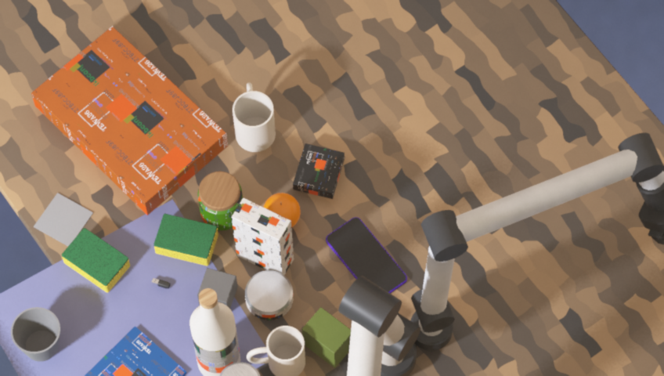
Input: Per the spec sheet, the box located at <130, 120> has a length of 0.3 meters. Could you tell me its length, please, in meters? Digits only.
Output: 0.3
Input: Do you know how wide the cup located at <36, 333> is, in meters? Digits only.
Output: 0.1
